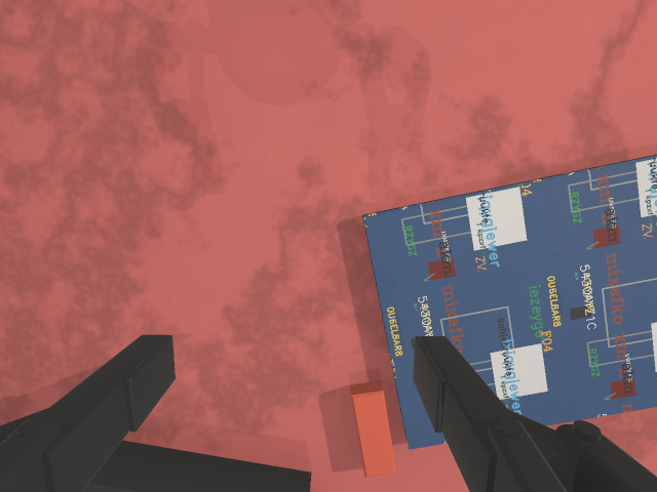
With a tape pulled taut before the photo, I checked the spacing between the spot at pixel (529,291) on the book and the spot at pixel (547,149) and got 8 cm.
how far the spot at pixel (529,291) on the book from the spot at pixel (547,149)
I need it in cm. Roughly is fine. Straight line: 8 cm.
